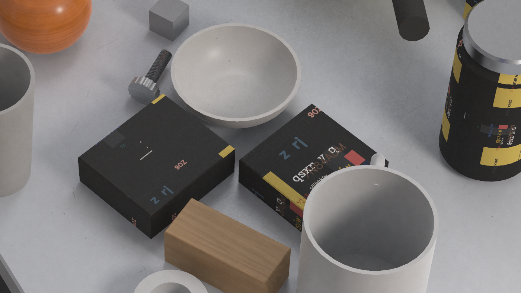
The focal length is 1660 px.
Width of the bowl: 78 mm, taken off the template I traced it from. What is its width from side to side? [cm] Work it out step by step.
Real span = 7.8 cm (given)
No estimate is needed, so the answer is 7.8 cm.
